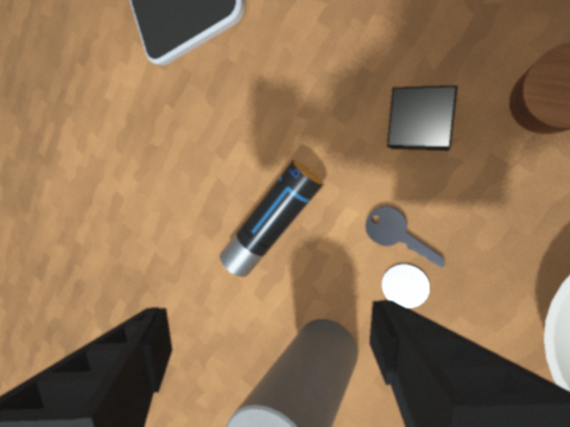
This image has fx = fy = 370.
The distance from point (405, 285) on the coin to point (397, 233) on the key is 2.7 cm.
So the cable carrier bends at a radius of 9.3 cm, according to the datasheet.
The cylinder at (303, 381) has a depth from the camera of 15 cm.
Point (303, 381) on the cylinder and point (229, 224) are 10.6 cm apart.
